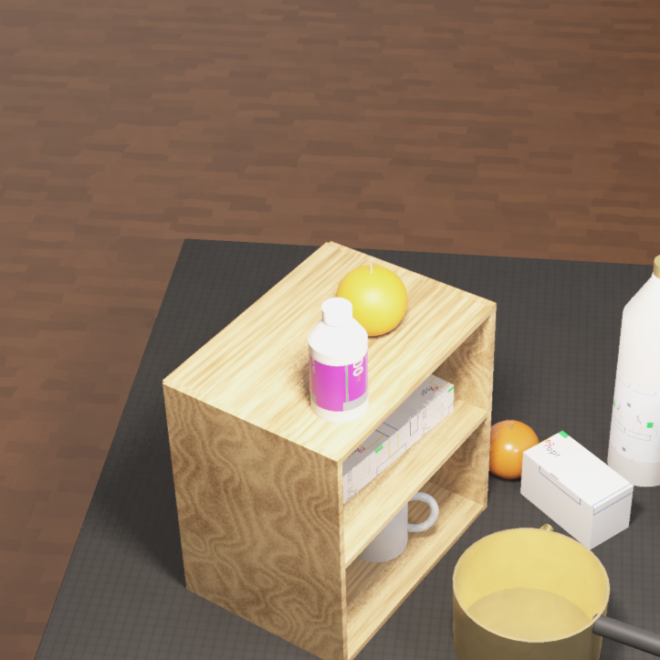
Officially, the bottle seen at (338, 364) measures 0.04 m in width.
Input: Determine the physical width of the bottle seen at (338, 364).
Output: No need to estimate: it's 0.04 m.
